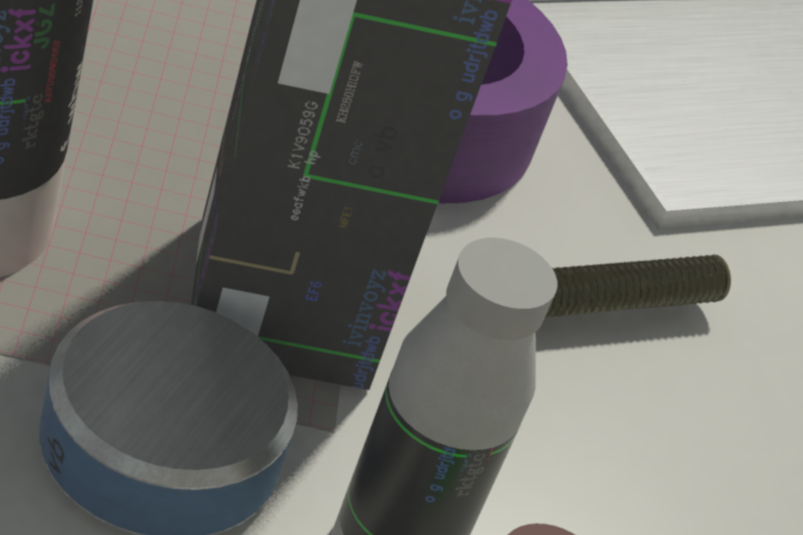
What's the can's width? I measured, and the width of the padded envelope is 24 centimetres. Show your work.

Distance ≈ 59.3 cm
Edge pixels: (47, 382), (284, 457)
Apparent size = √((284 − 47)² + (457 − 382)²) = 249 px
Focal length ≈ 1790 px
Physical size = distance × apparent size / focal length = 59.3 × 249 / 1790 = 8.2 cm
